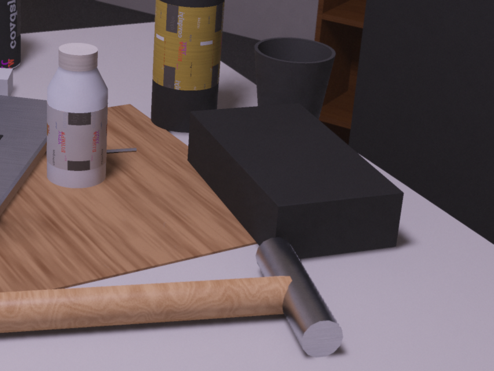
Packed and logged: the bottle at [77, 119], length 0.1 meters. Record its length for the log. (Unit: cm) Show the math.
Real size = 10.0 cm (as stated)
So the length is 10.0 cm.
